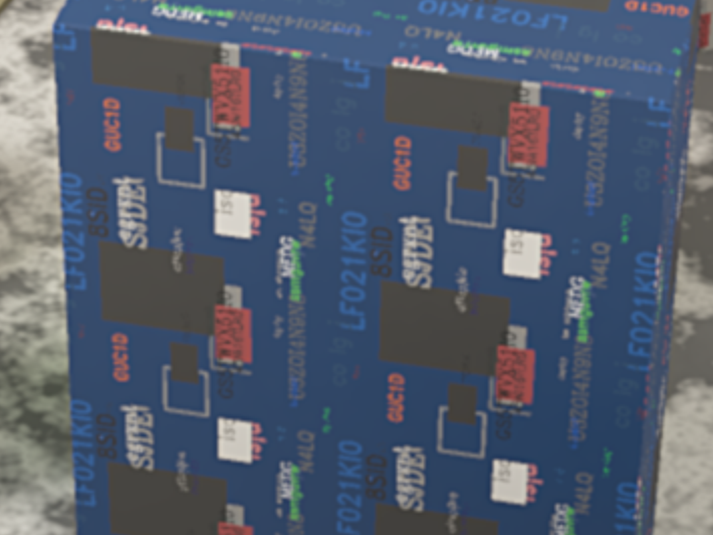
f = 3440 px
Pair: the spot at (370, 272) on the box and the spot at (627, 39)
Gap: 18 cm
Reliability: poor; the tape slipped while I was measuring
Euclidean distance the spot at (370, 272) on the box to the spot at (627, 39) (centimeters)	9.8
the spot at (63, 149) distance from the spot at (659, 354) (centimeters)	18.2
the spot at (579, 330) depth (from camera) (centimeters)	95.7
